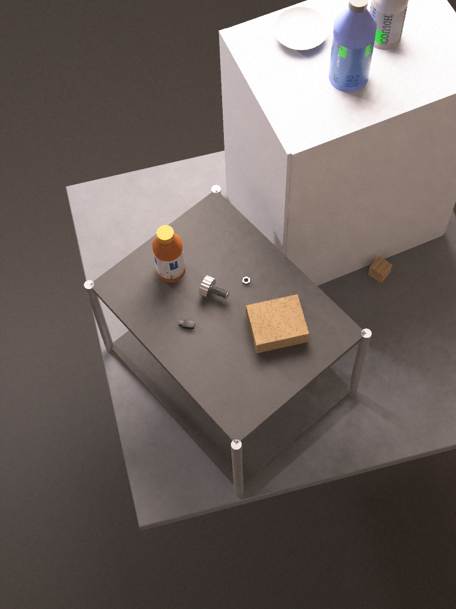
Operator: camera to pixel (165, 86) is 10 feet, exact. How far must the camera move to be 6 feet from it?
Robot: That would be 4 feet.
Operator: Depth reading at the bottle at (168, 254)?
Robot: It's 4.8 feet away.
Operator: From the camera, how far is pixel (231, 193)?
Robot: The depth is 6.1 feet.
